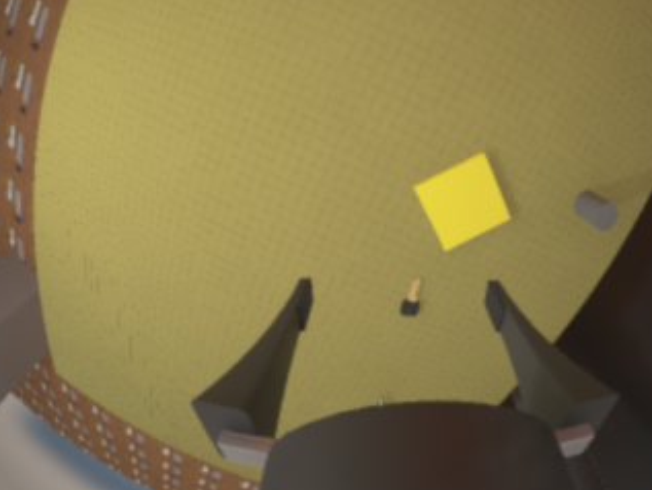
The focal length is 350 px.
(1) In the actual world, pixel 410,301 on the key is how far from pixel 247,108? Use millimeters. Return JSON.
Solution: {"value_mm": 248}
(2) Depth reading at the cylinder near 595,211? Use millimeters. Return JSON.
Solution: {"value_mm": 249}
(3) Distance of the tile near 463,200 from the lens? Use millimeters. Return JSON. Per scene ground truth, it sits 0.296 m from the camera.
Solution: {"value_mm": 296}
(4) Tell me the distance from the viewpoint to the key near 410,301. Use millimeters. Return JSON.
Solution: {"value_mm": 352}
